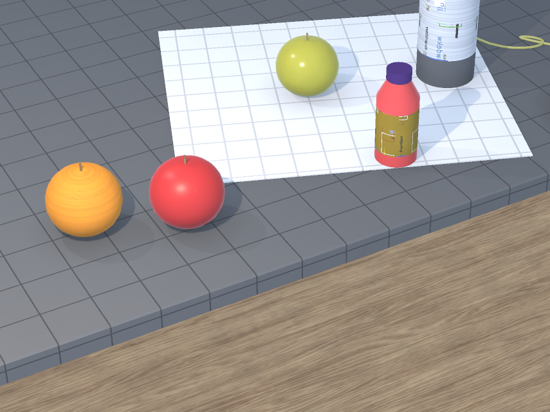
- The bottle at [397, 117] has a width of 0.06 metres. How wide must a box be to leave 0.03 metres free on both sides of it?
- 0.12 metres
